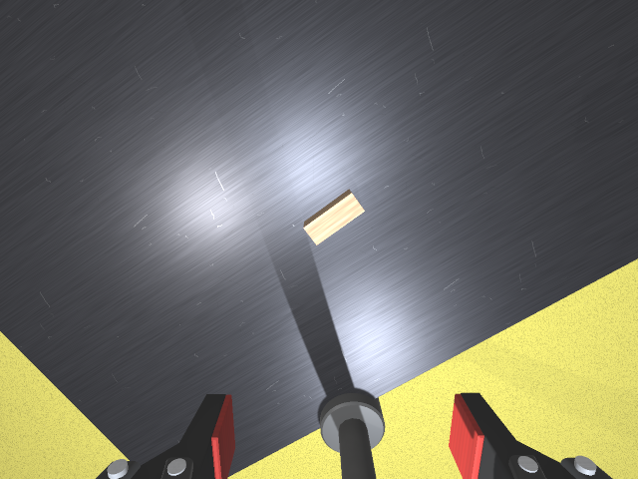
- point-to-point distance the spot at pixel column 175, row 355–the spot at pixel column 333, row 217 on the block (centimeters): 28.8
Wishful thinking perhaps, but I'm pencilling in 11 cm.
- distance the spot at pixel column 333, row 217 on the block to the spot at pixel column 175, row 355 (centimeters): 28.8
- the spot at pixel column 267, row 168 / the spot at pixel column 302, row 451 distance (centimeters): 127
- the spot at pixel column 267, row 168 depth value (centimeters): 41.8
